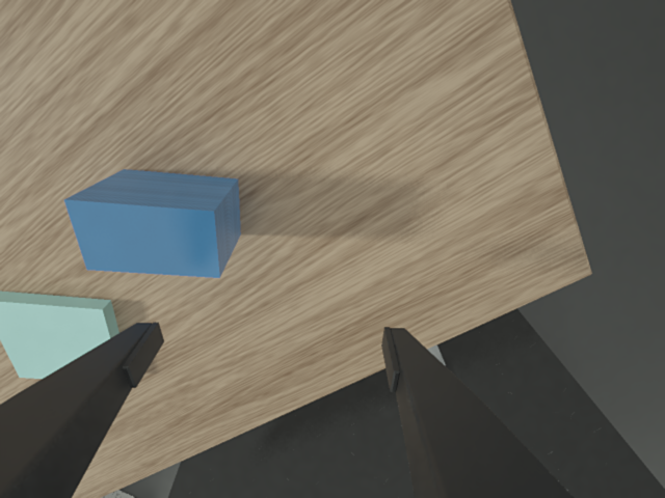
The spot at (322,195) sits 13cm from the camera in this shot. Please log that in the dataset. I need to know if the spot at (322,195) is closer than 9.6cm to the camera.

No

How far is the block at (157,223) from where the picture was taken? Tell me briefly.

Depth: 9.8cm.

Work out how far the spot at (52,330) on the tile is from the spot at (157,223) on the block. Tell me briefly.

I get 10.5cm.

